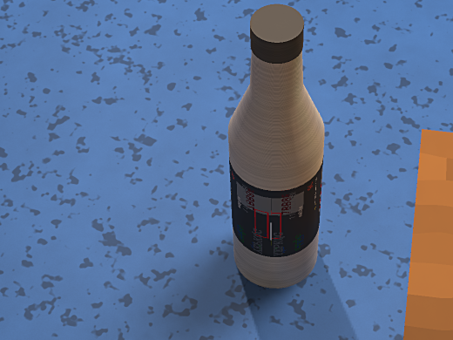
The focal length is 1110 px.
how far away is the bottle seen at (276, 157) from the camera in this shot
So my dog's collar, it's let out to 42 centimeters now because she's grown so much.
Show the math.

Real span ≈ 5.8 cm
Edge pixels: (228, 146), (323, 146)
Apparent span = 323 - 228 = 95 px
Depth = focal length · real span / apparent span = 1110 · 5.8 / 95 = 67.8 cm
